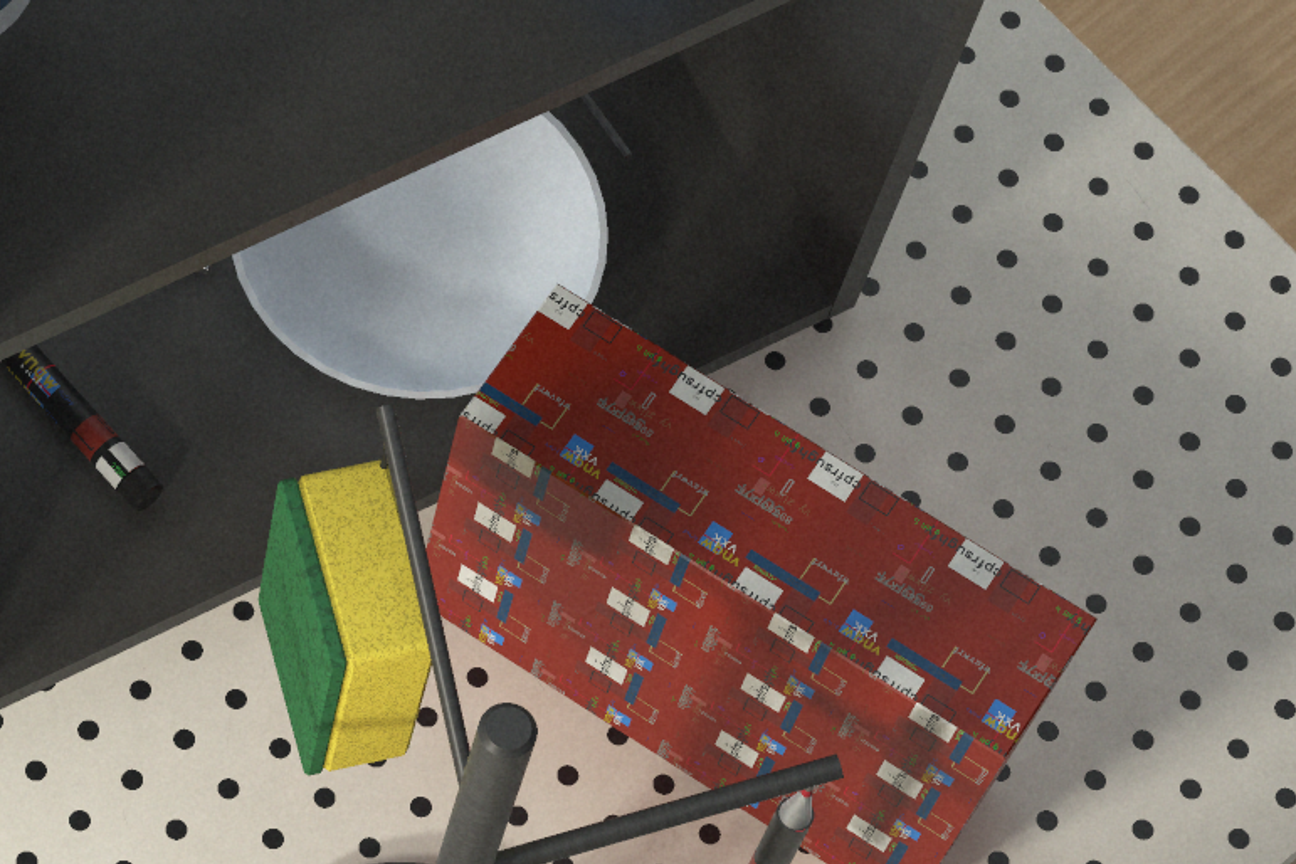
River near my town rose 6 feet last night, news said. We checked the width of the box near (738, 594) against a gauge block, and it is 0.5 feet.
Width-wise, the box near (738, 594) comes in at 0.5 feet.
